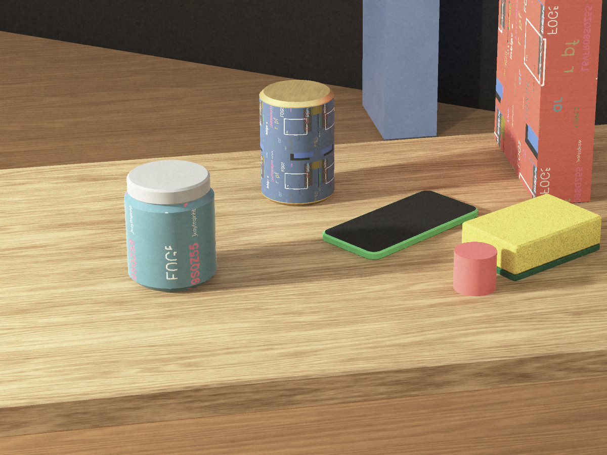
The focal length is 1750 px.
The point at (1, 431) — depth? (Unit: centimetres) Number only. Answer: 139
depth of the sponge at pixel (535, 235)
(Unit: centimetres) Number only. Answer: 159
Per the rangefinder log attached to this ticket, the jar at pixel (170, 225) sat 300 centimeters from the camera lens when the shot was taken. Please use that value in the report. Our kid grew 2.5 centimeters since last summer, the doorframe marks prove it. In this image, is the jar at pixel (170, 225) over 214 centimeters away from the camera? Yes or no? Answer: yes
